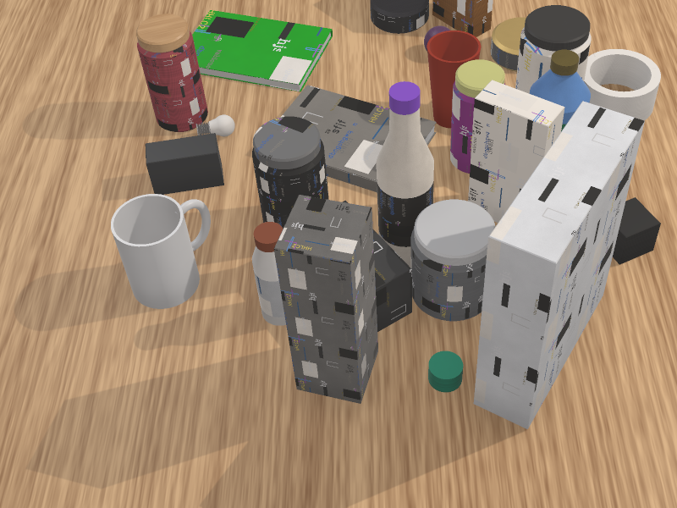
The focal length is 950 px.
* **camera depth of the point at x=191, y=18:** 55.9 inches
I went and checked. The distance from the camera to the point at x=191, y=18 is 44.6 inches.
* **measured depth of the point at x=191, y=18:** 44.6 inches
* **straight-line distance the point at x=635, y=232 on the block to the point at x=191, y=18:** 23.5 inches
